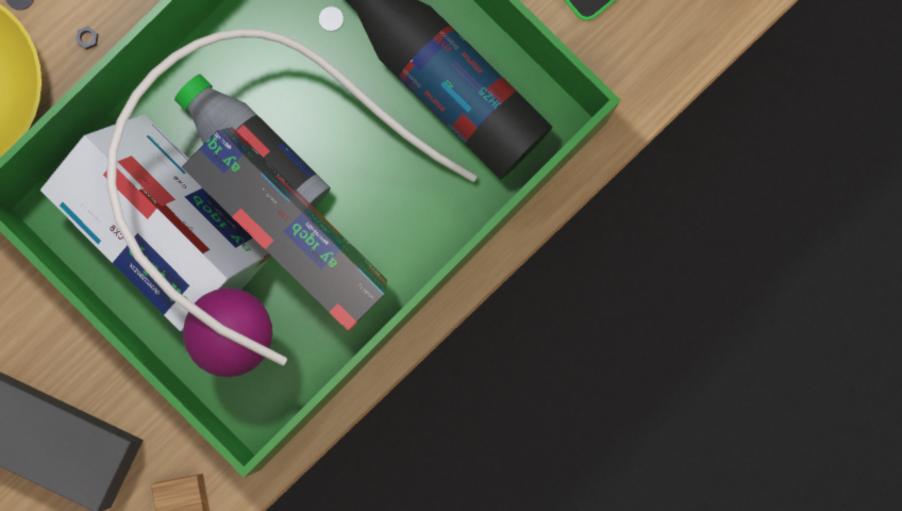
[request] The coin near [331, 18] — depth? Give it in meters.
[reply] about 1.49m
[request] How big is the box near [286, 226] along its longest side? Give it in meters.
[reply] about 0.17m
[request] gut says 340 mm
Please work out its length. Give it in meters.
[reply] about 0.17m
